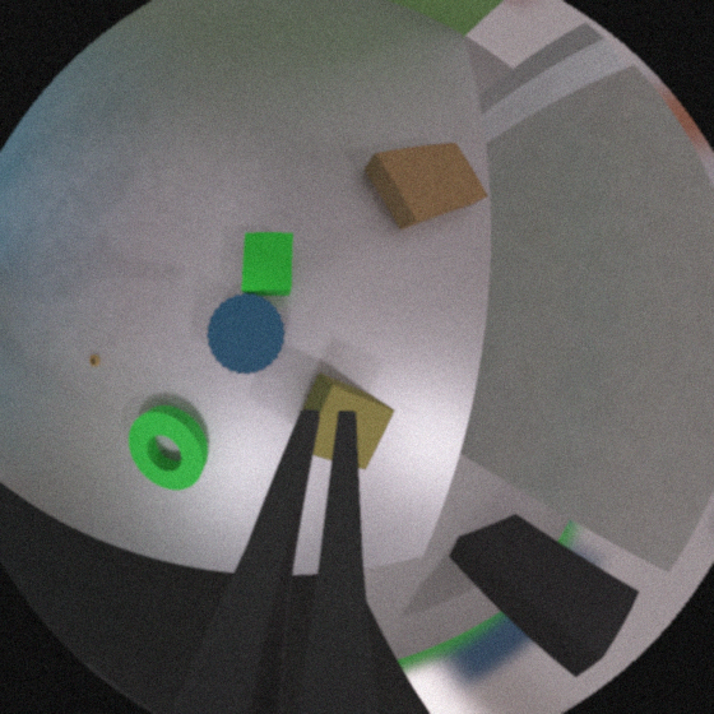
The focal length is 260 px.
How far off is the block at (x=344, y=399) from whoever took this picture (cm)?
about 16cm

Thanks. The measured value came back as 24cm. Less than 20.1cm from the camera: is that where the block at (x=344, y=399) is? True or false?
false

